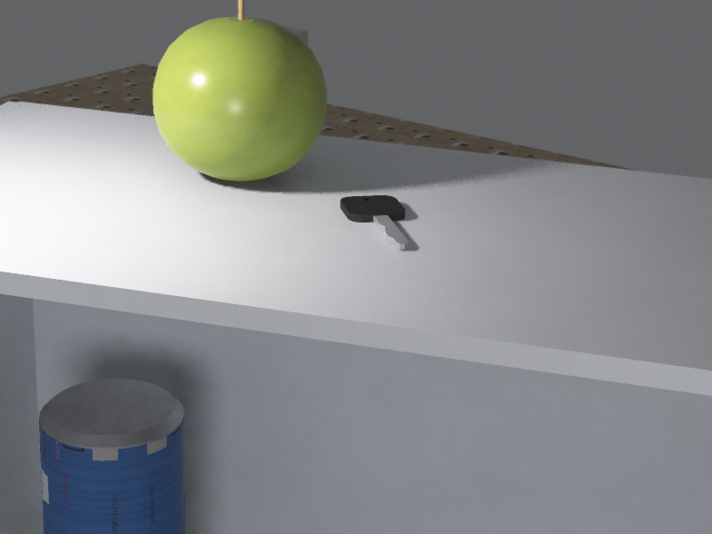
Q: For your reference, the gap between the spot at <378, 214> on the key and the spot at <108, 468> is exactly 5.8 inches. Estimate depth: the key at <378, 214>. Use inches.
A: Roughly 19 inches.
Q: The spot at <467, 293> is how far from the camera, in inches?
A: Roughly 16.8 inches.
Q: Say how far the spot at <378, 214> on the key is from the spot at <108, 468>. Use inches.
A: 5.8 inches.
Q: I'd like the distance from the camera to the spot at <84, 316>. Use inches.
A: Roughly 25.1 inches.
